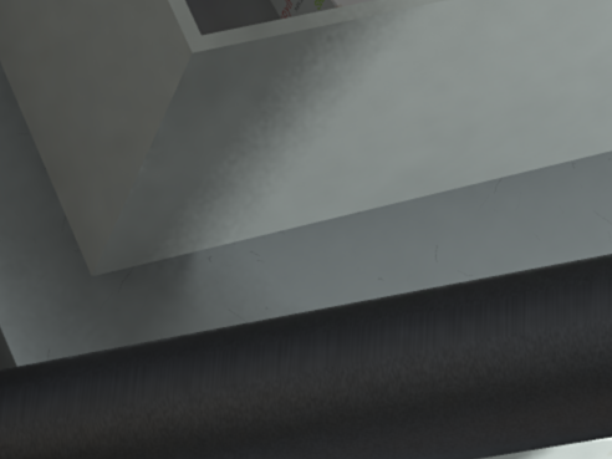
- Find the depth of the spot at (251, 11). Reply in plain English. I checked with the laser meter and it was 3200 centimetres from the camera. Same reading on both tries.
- 3200 centimetres can't be right. It looks like about 126.5 centimetres.
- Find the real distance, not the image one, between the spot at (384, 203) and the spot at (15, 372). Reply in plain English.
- Straight line: 26.1 centimetres.
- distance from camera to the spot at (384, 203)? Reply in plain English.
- Roughly 123.3 centimetres.
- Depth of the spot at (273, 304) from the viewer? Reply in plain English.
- It's 119.2 centimetres away.
